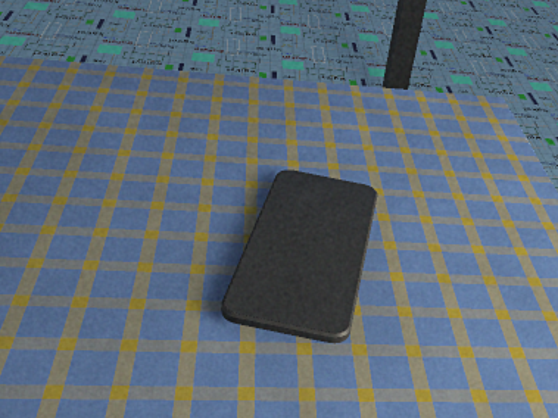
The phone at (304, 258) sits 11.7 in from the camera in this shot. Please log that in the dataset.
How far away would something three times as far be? 35.1 in
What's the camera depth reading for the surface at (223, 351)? around 10.1 in
